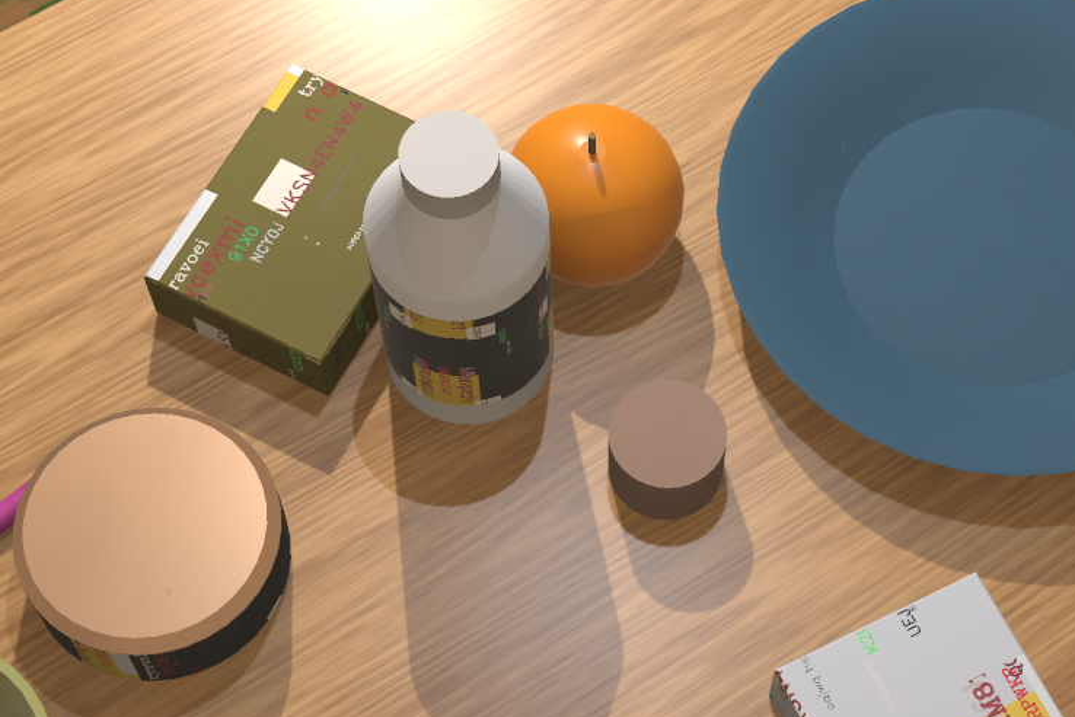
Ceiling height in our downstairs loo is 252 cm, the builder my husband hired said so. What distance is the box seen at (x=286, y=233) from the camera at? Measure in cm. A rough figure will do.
The box seen at (x=286, y=233) sits about 81 cm away.
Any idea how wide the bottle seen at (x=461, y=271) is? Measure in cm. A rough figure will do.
Somewhere near 6 cm.
